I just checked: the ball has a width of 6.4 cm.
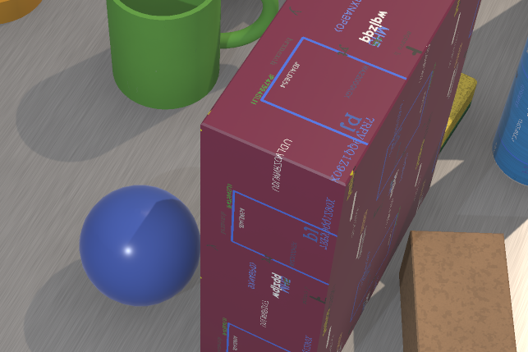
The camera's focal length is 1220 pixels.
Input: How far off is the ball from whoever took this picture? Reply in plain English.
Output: The camera depth at the ball is 63 cm.
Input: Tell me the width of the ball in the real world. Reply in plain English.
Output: The ball measures 6.4 cm across.
